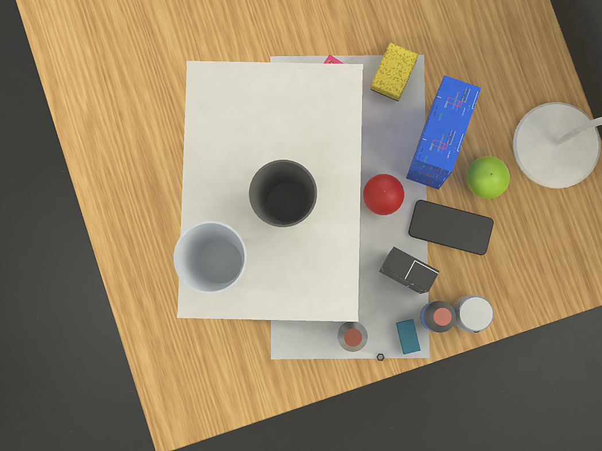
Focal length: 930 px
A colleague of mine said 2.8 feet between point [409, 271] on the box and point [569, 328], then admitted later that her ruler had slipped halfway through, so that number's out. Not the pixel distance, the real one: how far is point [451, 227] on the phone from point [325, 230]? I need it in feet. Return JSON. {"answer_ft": 1.7}
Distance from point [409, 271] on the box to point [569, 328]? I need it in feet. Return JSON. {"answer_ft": 3.5}
